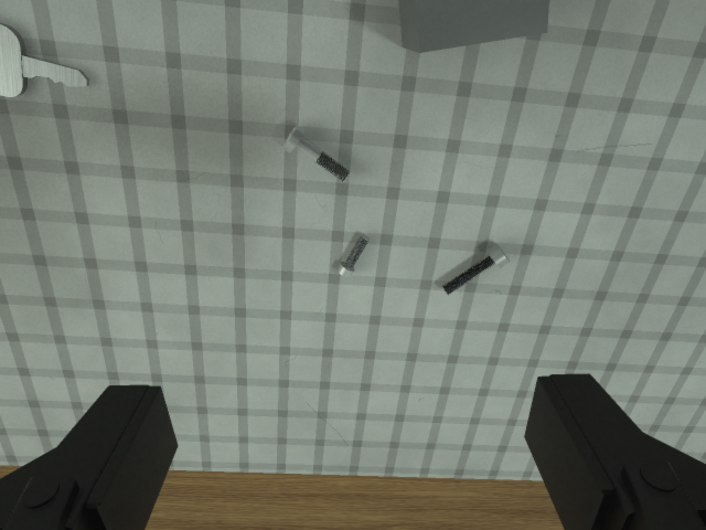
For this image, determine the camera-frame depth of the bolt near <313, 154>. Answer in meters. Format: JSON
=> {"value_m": 0.189}
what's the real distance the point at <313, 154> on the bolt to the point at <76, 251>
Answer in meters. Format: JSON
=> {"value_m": 0.125}
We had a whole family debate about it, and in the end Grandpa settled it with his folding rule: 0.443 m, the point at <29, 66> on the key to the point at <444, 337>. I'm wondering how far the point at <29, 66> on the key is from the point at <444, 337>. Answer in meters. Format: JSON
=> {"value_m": 0.443}
